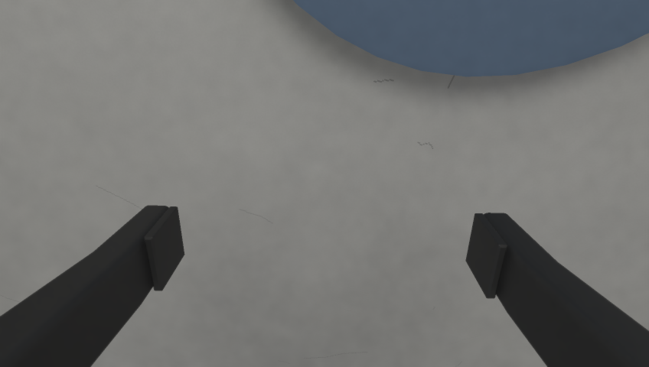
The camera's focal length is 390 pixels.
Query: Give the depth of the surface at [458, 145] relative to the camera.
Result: Around 21 cm.
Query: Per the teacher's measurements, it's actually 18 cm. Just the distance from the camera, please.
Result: 18 cm.
